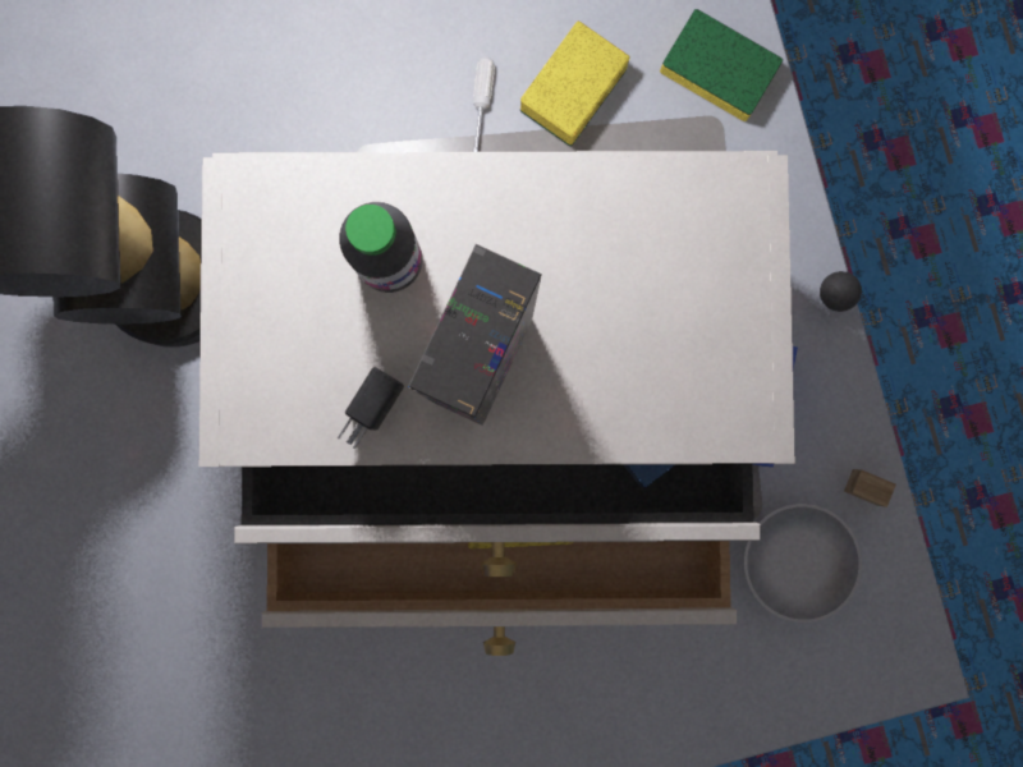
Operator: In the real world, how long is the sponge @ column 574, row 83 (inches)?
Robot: Roughly 4.1 inches
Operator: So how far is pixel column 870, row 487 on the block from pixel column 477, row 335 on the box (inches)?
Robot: Roughly 23 inches
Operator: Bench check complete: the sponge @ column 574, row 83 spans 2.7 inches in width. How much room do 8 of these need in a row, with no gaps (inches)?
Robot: 21.6 inches
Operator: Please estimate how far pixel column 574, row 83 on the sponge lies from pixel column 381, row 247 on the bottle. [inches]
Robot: Roughly 17.5 inches
